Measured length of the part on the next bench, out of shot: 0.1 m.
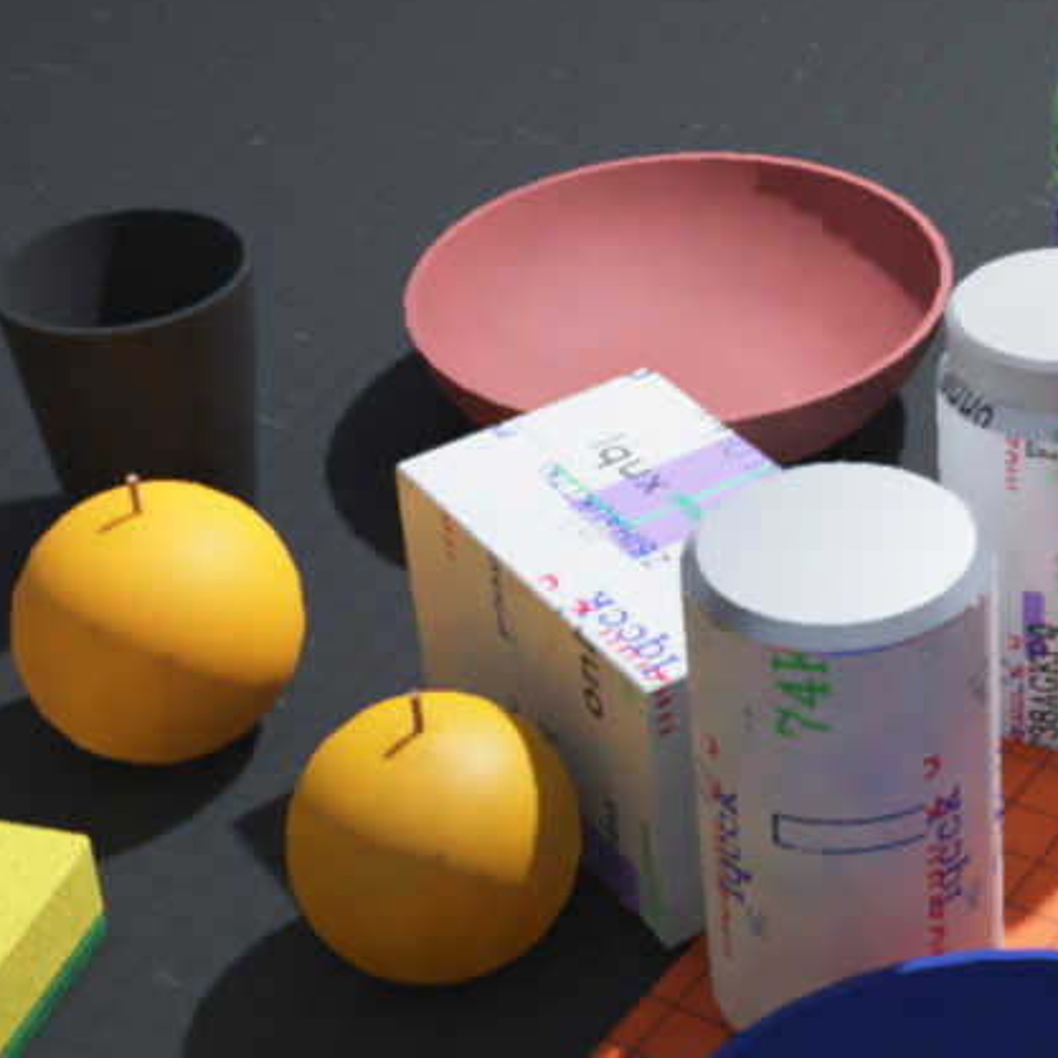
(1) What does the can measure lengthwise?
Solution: 0.11 m
